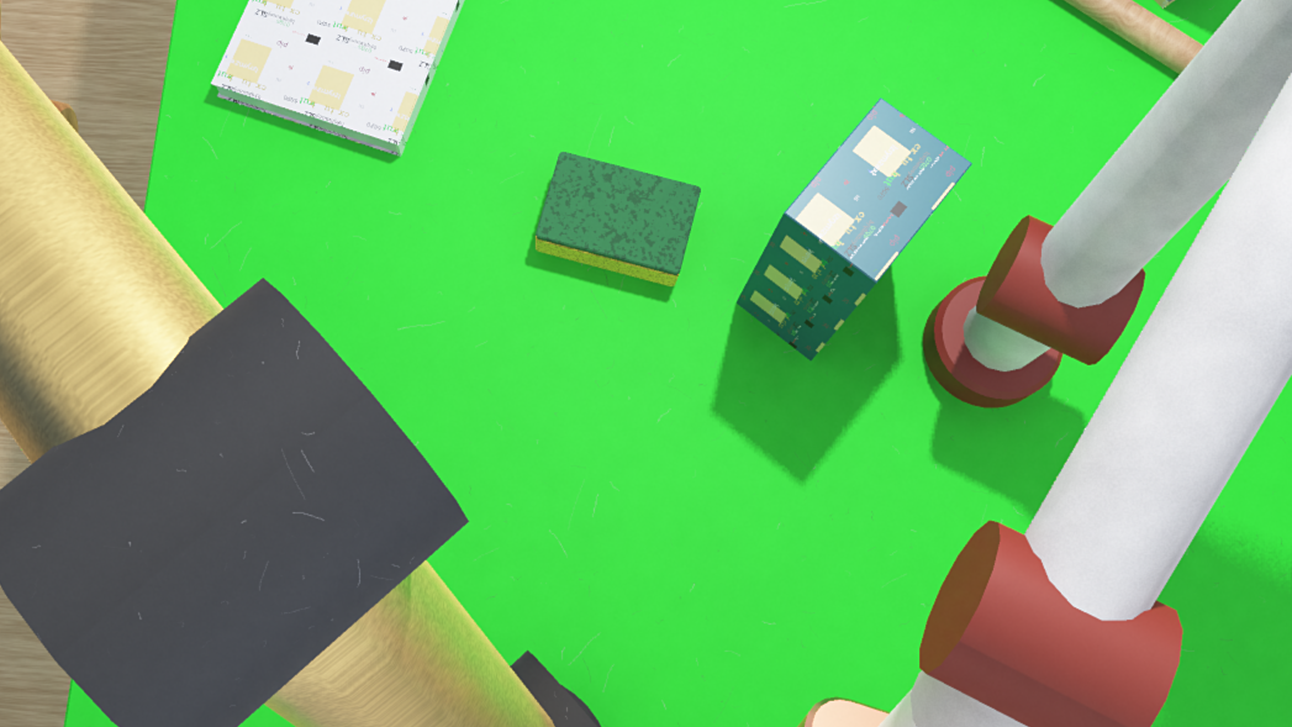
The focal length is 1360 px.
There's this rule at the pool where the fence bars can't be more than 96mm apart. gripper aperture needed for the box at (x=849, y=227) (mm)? 63
